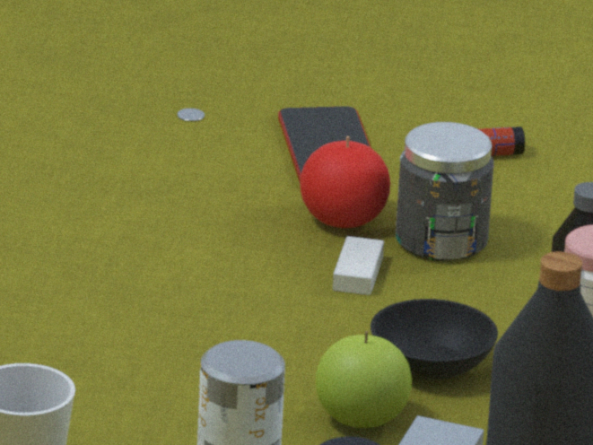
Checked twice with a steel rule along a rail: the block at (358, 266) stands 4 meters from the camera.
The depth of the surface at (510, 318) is 3.96 meters.
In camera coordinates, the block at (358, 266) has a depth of 4 meters.
